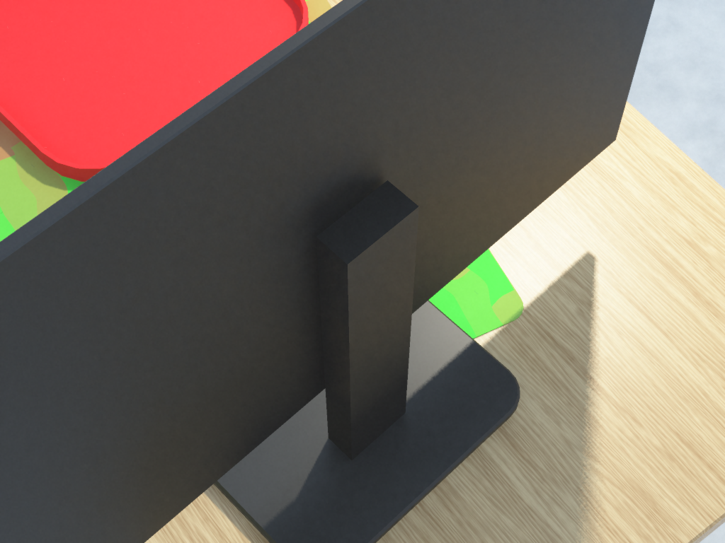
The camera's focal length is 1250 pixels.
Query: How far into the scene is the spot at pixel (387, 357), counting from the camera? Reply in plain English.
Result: It's about 32.2 inches away.
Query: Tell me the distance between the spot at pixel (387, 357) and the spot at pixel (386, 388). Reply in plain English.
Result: It's about 1.8 inches.
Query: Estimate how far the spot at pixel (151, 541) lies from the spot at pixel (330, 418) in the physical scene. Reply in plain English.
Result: That's roughly 6.1 inches.
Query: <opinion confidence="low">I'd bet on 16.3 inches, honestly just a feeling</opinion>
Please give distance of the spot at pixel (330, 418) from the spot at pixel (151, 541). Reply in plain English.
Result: 6.1 inches
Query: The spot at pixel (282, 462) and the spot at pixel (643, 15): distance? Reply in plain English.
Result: About 15.8 inches.
